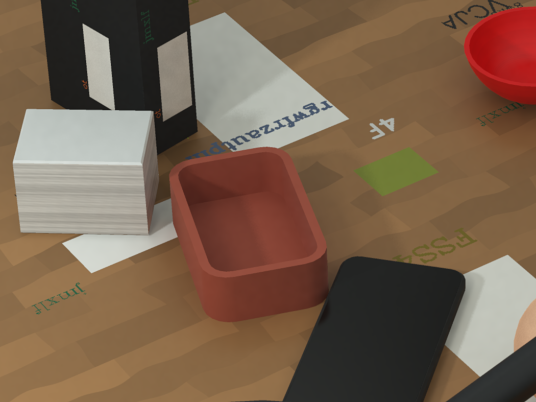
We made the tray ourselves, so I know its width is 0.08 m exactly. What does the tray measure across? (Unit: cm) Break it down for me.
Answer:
Real size = 8.0 cm, as given
So the width is 8.0 cm.
